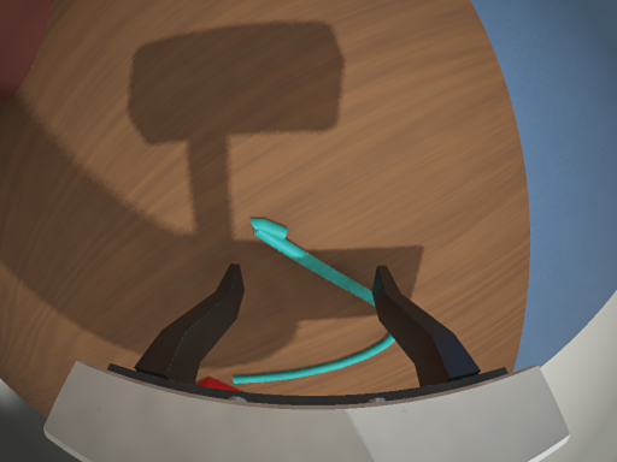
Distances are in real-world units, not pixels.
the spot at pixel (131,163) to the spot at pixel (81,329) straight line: 15 centimeters
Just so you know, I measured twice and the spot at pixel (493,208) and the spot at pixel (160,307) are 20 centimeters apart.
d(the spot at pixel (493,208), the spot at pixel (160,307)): 20 centimeters
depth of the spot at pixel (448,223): 12 centimeters
